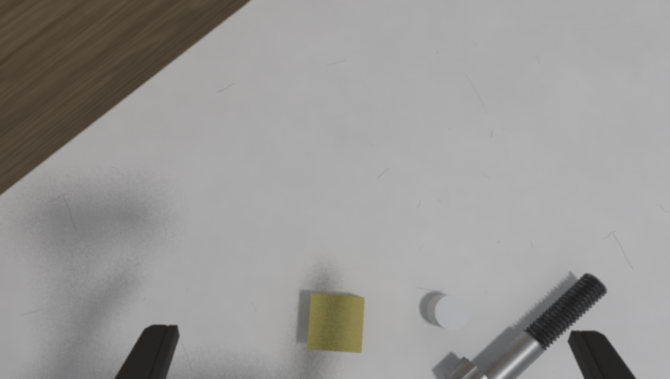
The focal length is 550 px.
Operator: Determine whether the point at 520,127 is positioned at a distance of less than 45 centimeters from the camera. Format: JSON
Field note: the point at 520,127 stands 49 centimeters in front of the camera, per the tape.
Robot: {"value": false}
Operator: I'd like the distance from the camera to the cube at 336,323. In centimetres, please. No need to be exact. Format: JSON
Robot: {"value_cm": 42}
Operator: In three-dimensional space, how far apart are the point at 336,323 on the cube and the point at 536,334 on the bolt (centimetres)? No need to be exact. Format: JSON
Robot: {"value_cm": 16}
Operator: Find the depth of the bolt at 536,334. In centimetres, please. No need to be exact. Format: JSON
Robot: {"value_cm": 43}
